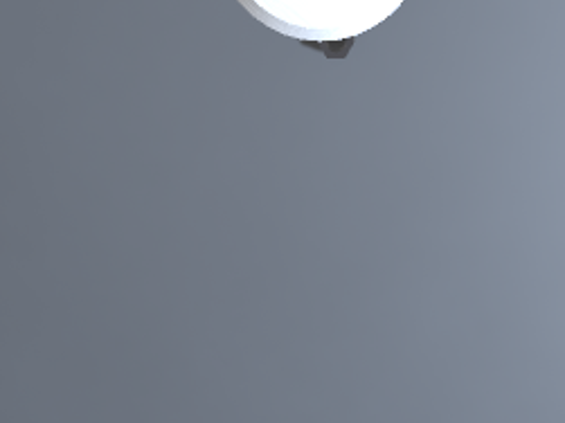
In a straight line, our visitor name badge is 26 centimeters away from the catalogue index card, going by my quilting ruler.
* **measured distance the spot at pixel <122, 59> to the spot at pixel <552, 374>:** 25 centimeters
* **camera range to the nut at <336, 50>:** 35.4 centimeters
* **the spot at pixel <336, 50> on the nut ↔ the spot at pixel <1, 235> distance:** 17.7 centimeters
